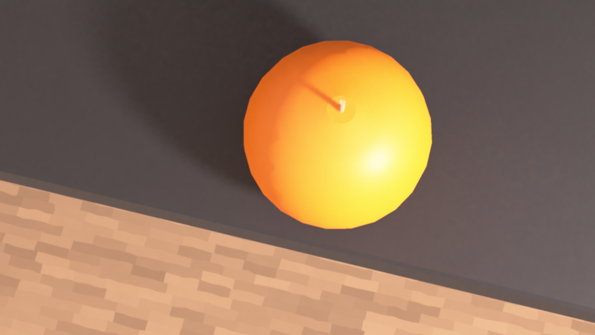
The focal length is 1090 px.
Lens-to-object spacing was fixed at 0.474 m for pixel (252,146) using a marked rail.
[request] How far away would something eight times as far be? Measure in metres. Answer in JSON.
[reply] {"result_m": 3.792}
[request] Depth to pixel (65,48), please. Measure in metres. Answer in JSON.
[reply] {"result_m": 0.542}
